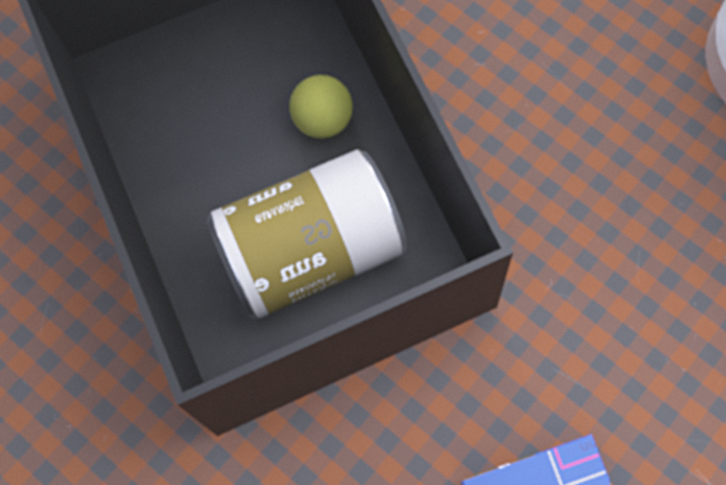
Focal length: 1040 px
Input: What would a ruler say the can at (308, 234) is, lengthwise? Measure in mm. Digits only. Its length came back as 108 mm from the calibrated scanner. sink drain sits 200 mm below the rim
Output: 108
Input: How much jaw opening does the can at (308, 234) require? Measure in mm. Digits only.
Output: 71
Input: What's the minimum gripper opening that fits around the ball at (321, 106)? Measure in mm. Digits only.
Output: 41
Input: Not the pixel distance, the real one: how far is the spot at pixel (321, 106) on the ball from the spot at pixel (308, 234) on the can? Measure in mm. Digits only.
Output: 105
